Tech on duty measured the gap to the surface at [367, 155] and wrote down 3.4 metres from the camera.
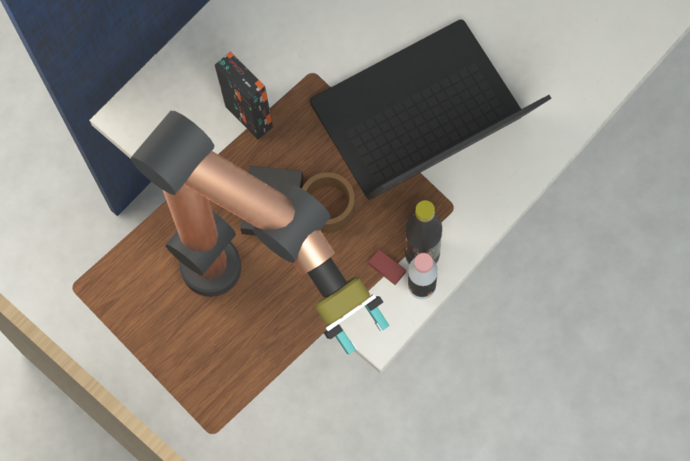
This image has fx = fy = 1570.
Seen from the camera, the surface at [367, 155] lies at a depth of 3.4 metres.
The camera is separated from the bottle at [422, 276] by 3.18 metres.
